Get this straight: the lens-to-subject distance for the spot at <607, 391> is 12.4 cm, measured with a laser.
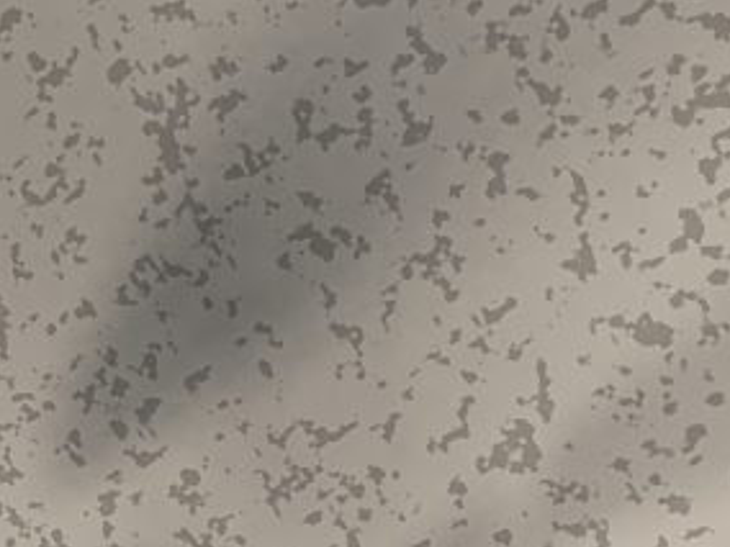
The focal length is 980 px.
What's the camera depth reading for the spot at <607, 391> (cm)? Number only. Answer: 12.4
